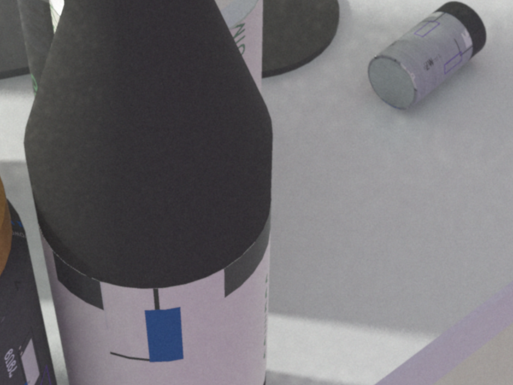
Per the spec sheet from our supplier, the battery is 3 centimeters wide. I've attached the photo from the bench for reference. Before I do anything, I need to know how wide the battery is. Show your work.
True size ≈ 3.0 cm, as given
No estimate is needed, so the answer is 3.0 cm.
